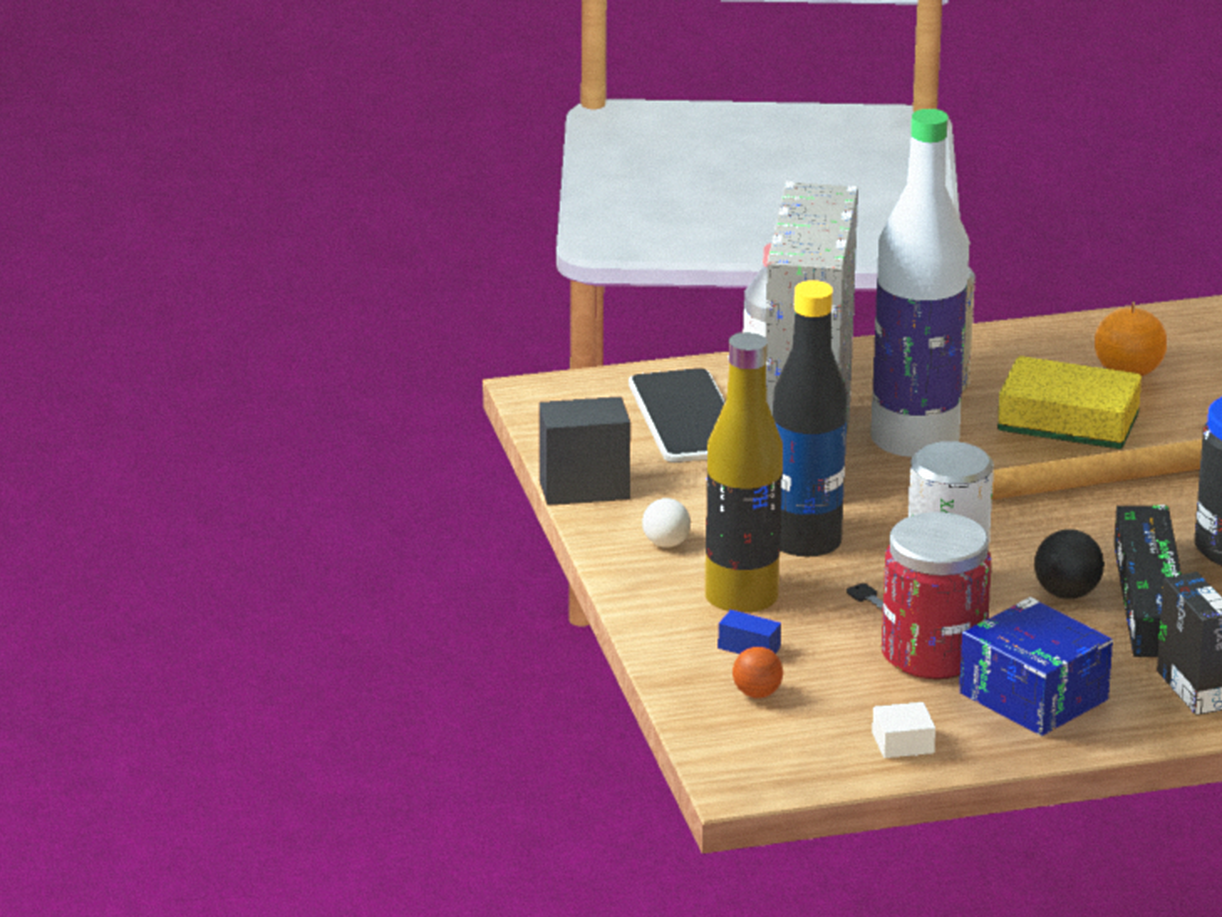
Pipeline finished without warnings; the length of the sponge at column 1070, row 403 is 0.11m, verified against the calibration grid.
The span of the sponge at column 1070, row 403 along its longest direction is 0.11m.
